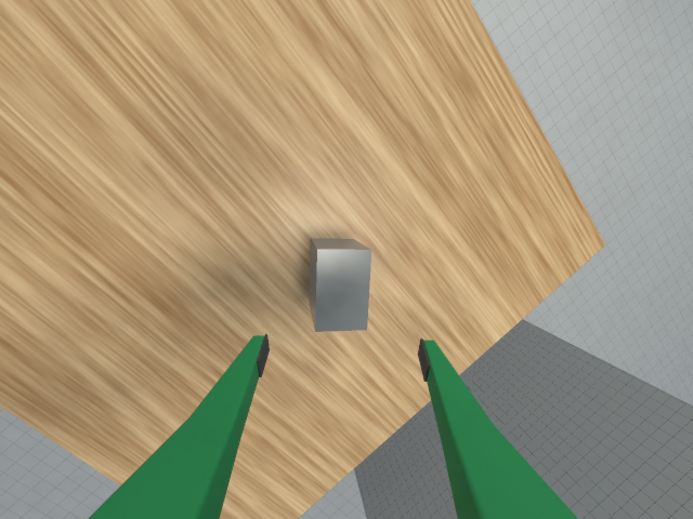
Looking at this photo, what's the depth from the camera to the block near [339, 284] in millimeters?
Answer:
Roughly 234 mm.
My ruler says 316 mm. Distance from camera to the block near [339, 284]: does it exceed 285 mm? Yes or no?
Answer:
Yes.
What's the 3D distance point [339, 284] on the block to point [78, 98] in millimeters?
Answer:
Roughly 322 mm.
